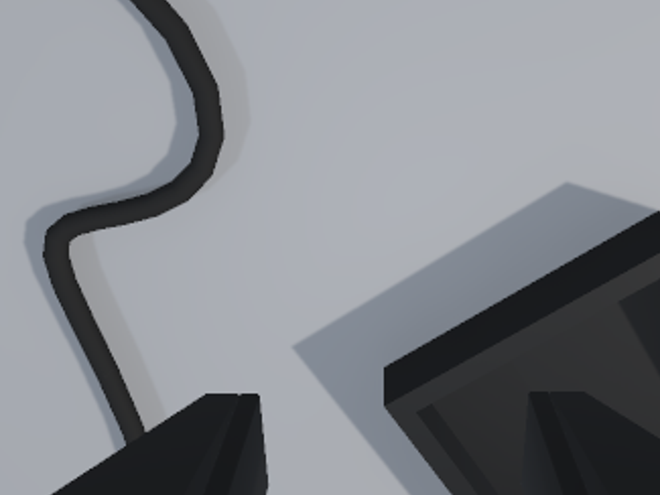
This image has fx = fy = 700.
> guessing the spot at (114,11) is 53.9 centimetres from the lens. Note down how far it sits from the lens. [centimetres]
18.4 centimetres
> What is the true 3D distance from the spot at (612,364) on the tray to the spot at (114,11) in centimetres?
17 centimetres
